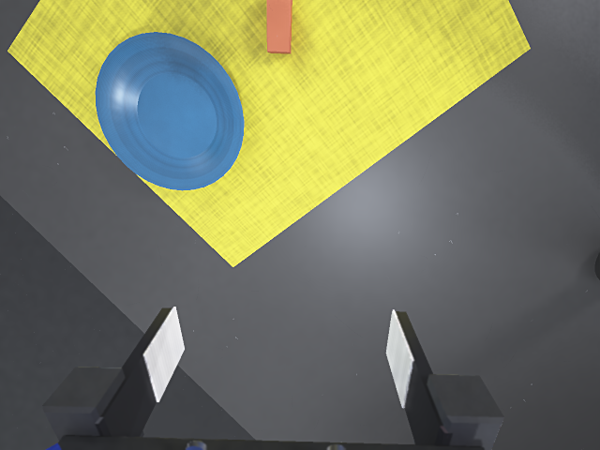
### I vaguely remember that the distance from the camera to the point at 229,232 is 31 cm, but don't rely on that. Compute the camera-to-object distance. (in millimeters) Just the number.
385

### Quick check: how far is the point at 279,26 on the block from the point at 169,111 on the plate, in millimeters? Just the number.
143

